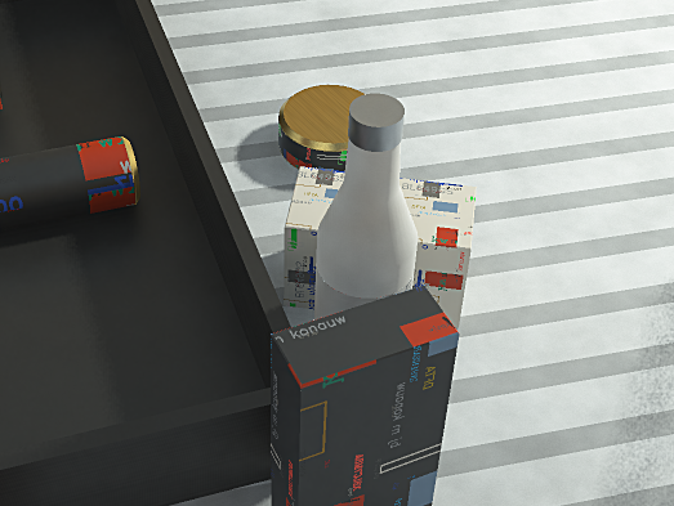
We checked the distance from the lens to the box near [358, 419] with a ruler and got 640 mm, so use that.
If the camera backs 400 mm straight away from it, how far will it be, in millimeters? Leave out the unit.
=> 1040
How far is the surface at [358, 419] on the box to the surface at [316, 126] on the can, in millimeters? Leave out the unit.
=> 366
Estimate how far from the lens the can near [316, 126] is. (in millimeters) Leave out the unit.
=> 953
